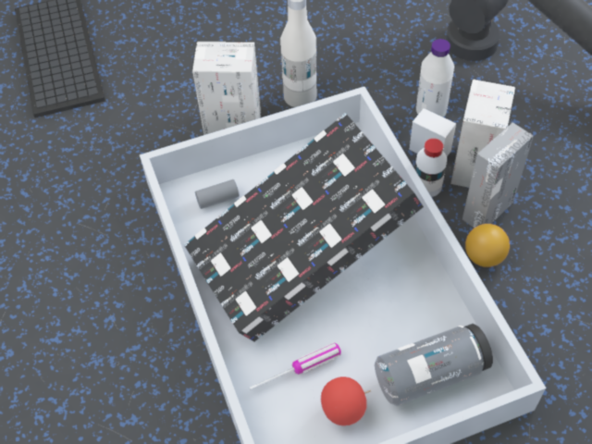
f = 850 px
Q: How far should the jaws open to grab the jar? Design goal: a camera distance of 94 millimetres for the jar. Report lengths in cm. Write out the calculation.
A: Depth ≈ 117.4 cm
Edge pixels: (424, 338), (443, 388)
Span in the image = sqrt((443 - 424)^2 + (388 - 338)^2) = 53 px
True span = depth * span in the image / focal length = 117.4 * 53 / 850 = 7.3 cm
